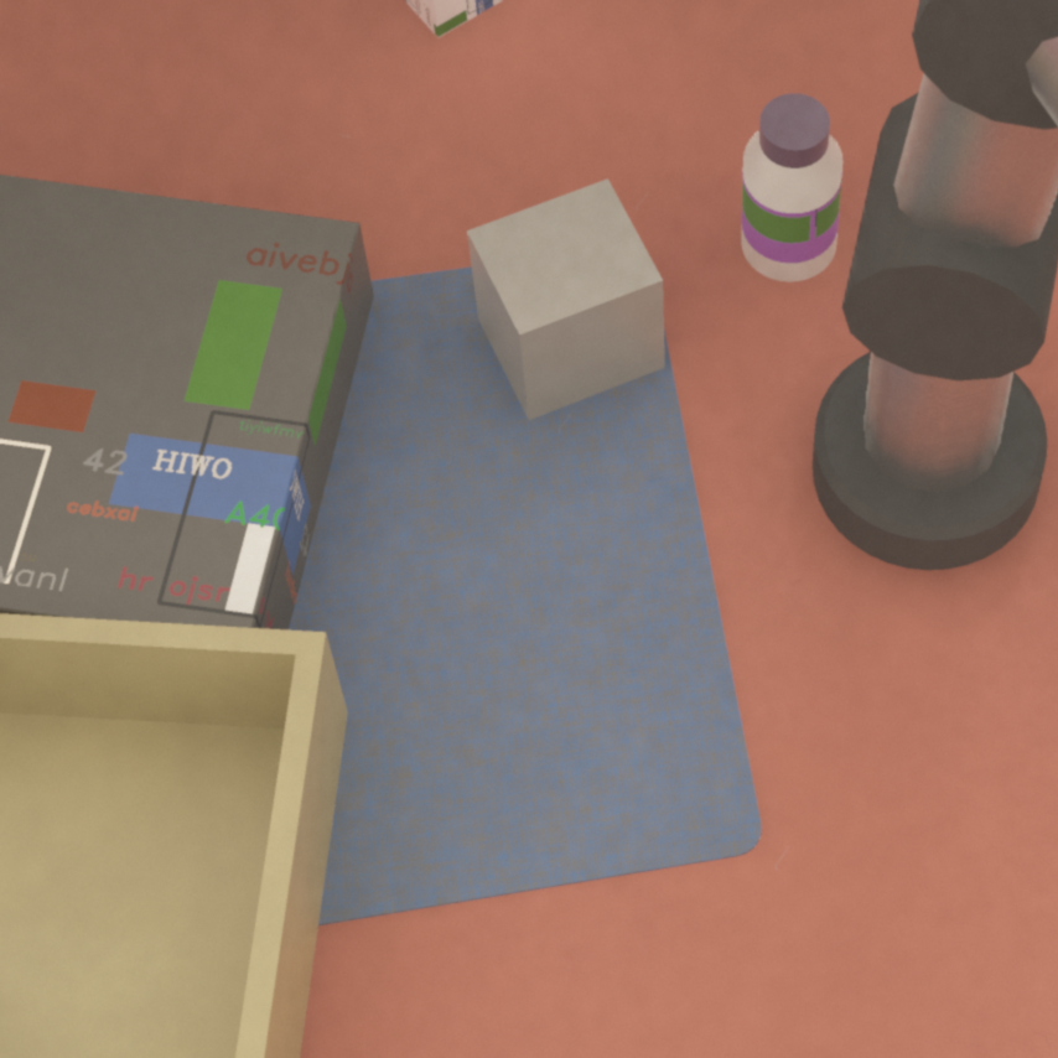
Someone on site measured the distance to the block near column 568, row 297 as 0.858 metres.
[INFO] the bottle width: 0.032 metres
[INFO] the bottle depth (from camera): 0.883 metres
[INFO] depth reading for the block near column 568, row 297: 0.858 metres
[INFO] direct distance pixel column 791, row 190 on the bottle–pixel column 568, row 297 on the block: 0.083 metres
